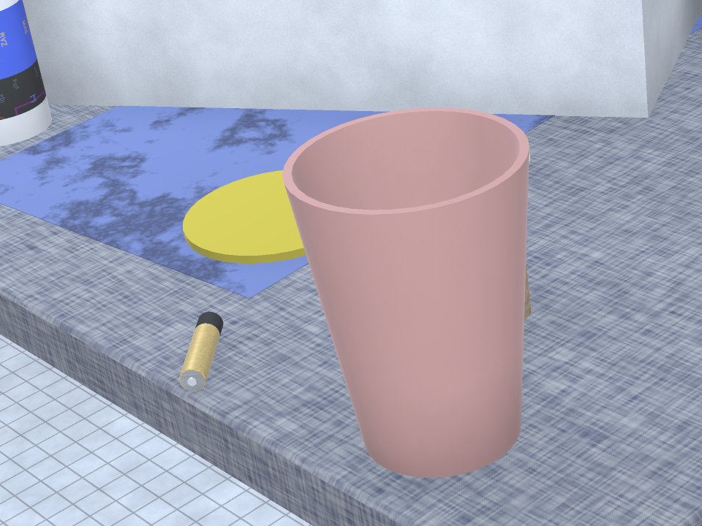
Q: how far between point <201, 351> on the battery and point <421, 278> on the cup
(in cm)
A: About 15.1 cm
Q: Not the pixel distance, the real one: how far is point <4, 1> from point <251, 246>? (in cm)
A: About 23.2 cm
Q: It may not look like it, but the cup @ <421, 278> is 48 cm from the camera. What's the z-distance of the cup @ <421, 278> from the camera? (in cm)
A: 48 cm
